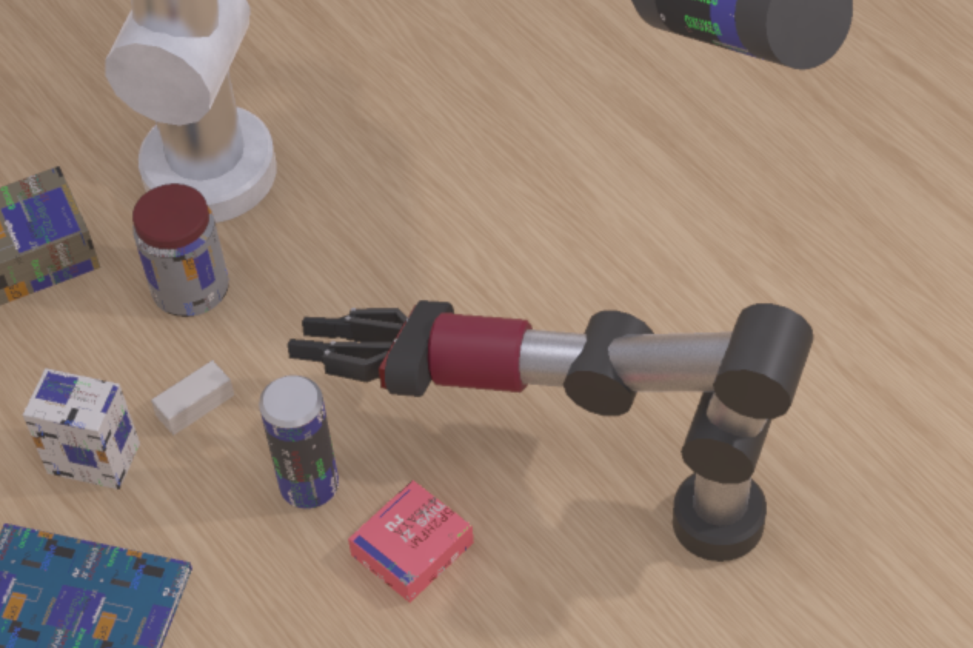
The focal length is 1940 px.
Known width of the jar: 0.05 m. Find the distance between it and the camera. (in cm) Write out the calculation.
Actual span = 5.0 cm (your figure)
Edge pixels: (141, 259), (219, 240)
Span in the image = sqrt((219 - 141)^2 + (259 - 240)^2) = 80 px
Depth = focal length * actual span / span in the image = 1940 * 5.0 / 80 = 121.2 cm
